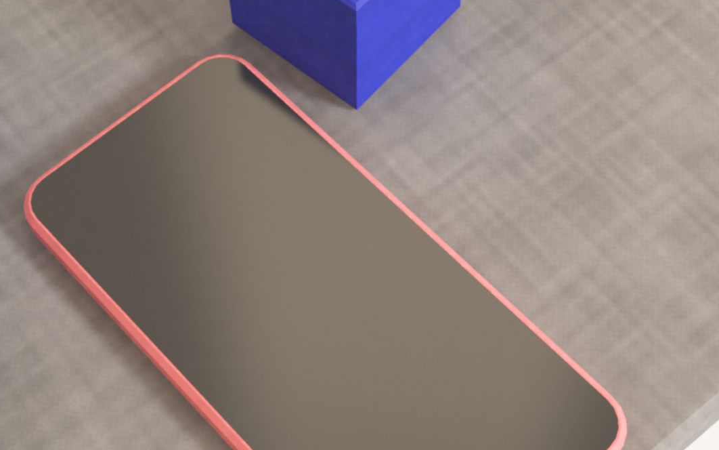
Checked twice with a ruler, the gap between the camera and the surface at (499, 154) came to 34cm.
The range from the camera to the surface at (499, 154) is 34cm.
